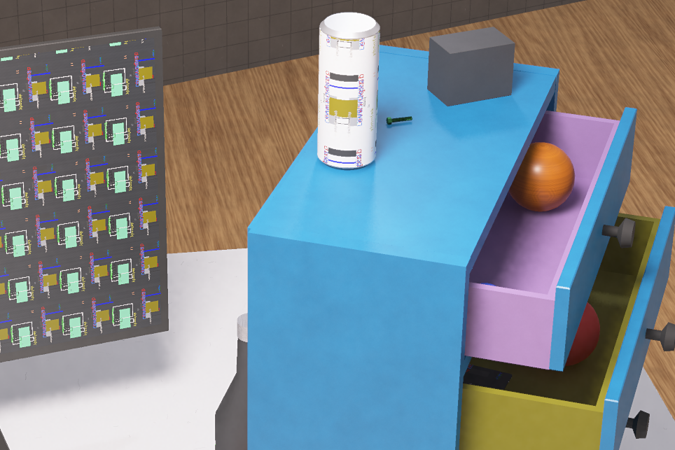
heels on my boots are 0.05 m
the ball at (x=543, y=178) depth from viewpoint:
1.91 m
